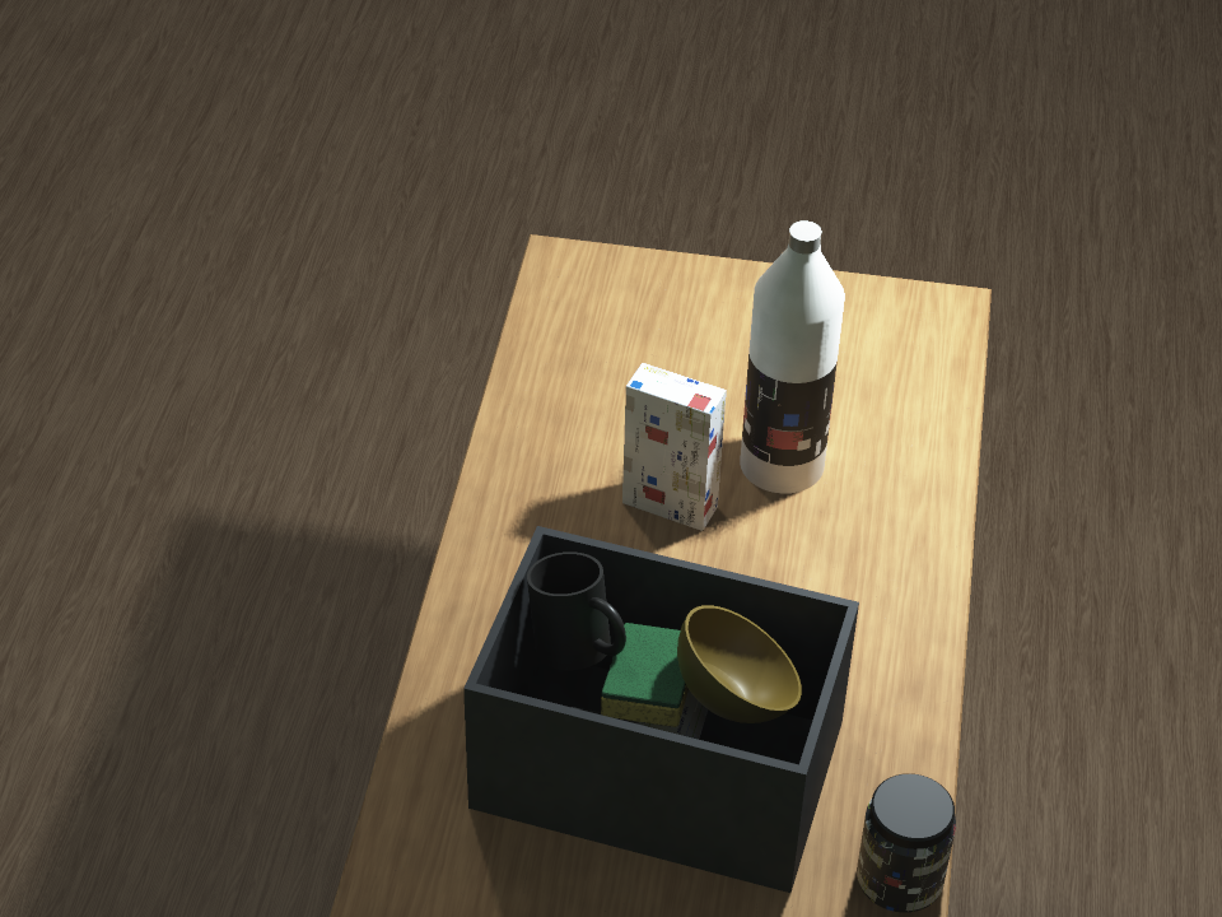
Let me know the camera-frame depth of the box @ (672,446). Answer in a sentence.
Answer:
The depth is 2.3 m.
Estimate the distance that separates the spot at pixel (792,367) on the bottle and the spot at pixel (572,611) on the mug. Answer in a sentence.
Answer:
My estimate is 0.4 m.
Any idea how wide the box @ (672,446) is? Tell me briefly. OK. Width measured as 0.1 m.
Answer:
0.1 m, going by the figure you gave.
